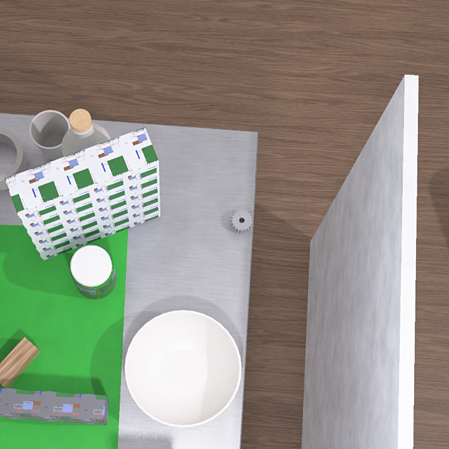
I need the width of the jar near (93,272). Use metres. ~0.07 m
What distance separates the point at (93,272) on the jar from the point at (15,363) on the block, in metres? ~0.19 m
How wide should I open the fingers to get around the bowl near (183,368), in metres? ~0.18 m
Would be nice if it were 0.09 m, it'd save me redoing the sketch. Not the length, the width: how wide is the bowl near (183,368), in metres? ~0.18 m
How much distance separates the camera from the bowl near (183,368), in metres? ~1.63 m
